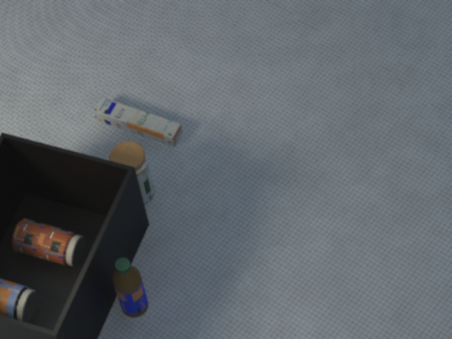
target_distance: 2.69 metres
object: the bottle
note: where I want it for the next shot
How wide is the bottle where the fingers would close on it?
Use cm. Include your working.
Depth ≈ 298.4 cm
Edge pixels: (116, 291), (142, 283)
Apparent span = √((142 - 116)² + (291 - 283)²) = 27 px
Focal length ≈ 1490 px
Real span = depth · apparent span / focal length = 298.4 · 27 / 1490 = 5.4 cm
